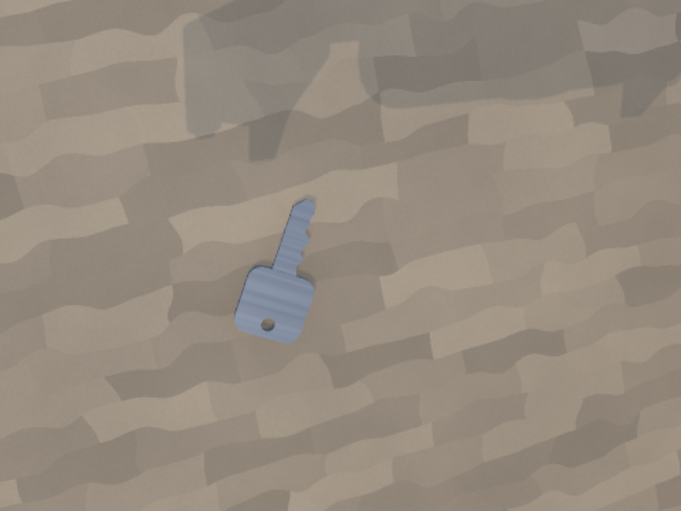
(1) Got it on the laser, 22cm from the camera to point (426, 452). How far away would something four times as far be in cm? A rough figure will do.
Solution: 88
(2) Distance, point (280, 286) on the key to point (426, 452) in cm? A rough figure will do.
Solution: 7
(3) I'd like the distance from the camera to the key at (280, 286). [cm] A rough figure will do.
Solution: 20
